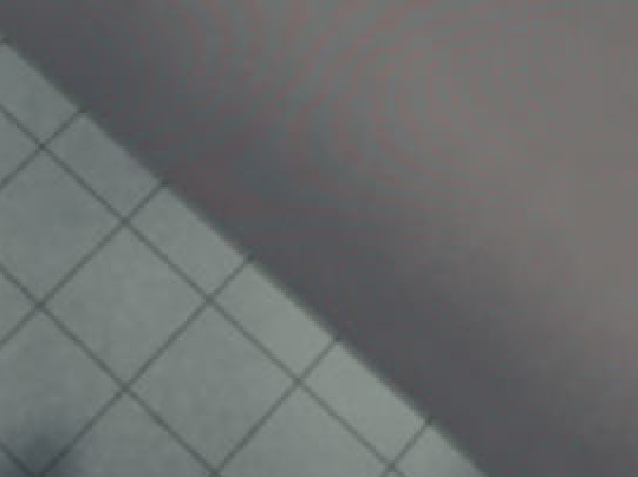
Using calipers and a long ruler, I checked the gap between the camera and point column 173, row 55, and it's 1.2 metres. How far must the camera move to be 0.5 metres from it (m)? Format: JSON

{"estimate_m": 0.7}

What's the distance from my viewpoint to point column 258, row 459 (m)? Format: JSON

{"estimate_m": 0.262}

